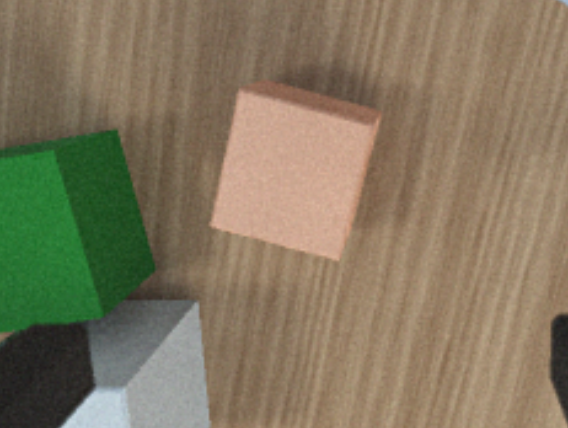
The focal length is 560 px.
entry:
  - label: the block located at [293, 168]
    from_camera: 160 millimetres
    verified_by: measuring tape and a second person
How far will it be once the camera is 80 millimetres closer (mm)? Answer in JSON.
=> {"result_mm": 80}
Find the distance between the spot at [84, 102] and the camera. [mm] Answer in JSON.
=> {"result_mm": 198}
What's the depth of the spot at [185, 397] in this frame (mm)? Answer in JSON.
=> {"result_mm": 204}
